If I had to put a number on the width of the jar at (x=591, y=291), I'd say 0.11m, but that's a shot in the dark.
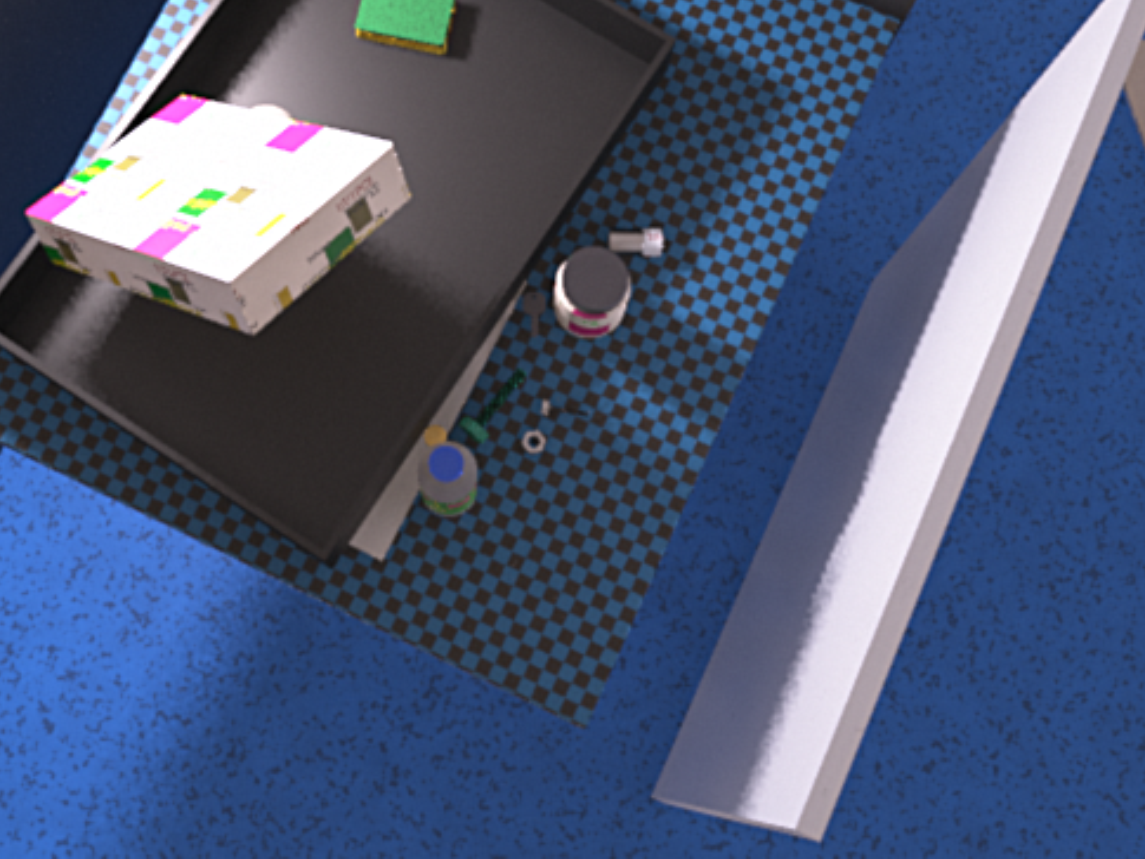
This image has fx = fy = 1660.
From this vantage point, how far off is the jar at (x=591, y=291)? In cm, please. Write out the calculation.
Actual size ~ 6.7 cm
Edges: (555, 291), (629, 291)
Size in pixels = 629 - 555 = 74 px
Distance = focal length * actual size / size in pixels = 1660 * 6.7 / 74 = 150.3 cm
